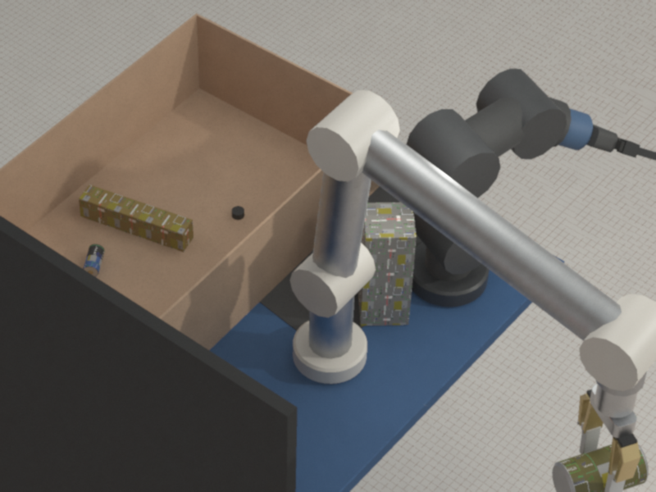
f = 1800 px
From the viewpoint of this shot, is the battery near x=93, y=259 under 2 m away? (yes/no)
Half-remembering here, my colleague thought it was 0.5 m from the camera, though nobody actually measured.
no

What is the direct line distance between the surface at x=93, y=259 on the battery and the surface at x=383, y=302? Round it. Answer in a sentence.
My estimate is 0.5 m.

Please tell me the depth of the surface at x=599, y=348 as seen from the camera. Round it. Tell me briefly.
Roughly 2.3 m from the viewpoint.

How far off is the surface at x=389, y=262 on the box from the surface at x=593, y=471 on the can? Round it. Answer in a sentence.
That's roughly 0.5 m.

